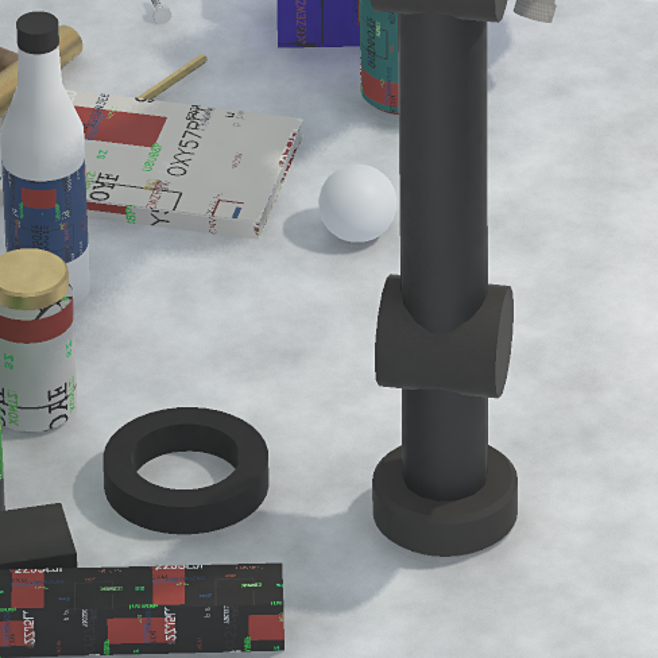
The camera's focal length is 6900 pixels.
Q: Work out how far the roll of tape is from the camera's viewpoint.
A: around 4.77 metres
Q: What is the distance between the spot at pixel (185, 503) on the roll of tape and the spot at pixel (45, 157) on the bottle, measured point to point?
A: around 0.3 metres
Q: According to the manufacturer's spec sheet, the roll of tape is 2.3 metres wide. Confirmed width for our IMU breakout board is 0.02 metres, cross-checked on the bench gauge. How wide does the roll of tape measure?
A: I think there's been a mix-up: it looks like 0.11 metres, not 2.3 metres.
